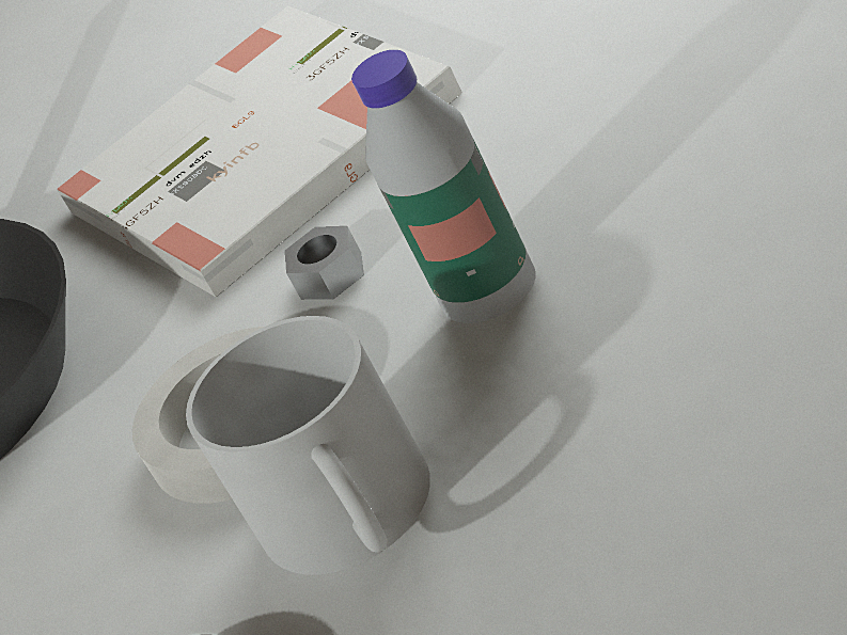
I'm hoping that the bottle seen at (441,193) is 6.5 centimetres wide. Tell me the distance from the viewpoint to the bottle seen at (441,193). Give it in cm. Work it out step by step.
True span ≈ 5.3 cm
Edges: (389, 208), (484, 161)
Apparent span = sqrt((484 - 389)^2 + (208 - 161)^2) = 106 px
Focal length ≈ 2310 px
Depth = focal length * true span / apparent span = 2310 * 5.3 / 106 = 115.5 cm
